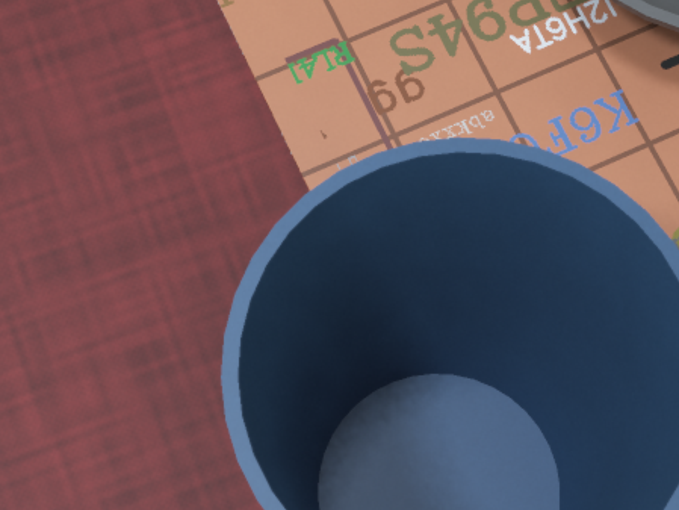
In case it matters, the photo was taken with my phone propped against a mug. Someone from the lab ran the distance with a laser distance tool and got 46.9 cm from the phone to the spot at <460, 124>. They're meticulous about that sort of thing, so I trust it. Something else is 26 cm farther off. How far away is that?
72.9 cm
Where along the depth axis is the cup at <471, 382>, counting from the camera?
44.3 cm
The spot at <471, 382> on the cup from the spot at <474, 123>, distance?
6.9 cm
